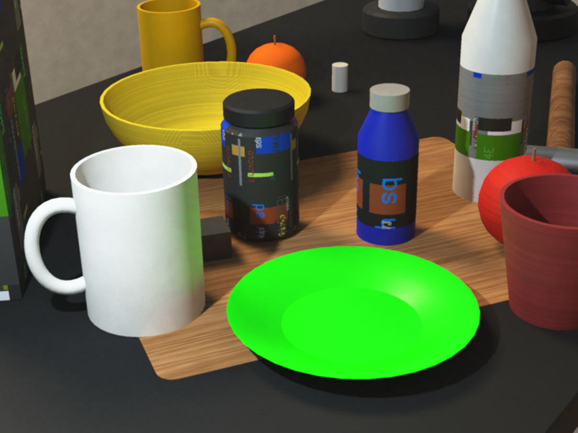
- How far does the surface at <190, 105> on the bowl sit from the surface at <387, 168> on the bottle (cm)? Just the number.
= 32.2
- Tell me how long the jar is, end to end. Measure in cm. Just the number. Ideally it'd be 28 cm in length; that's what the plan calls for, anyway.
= 12.2
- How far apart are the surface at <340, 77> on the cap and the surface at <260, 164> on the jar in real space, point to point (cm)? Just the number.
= 38.4
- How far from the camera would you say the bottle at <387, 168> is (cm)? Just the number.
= 73.1
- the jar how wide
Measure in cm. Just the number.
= 5.9
